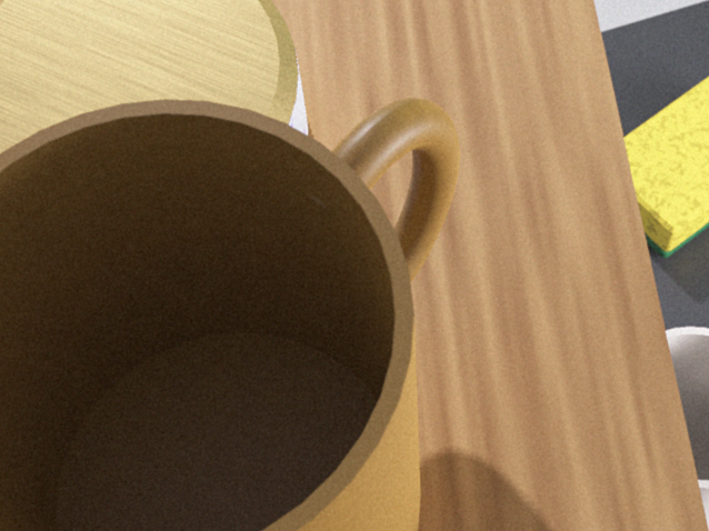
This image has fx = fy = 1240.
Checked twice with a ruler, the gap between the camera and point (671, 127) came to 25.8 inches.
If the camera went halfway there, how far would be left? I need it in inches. 12.9 inches
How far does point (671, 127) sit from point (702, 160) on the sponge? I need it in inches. about 1 inch
